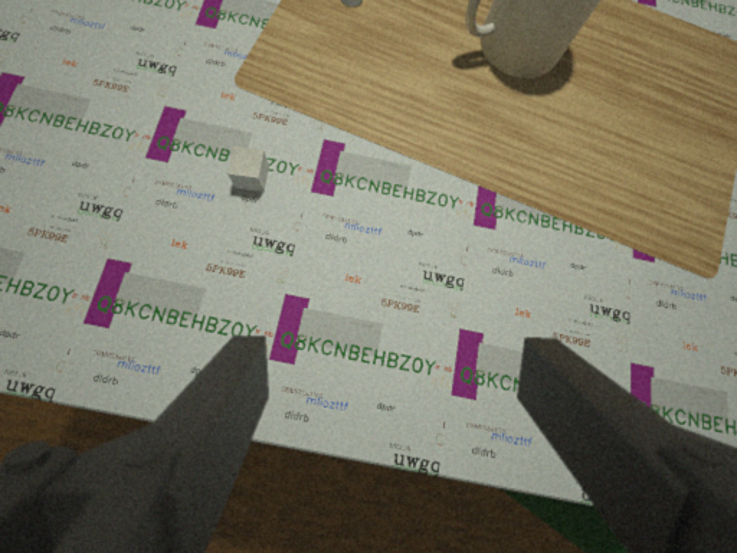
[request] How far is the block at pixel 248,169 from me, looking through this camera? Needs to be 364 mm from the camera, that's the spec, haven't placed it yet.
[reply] Around 338 mm.
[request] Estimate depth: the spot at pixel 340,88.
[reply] Around 394 mm.
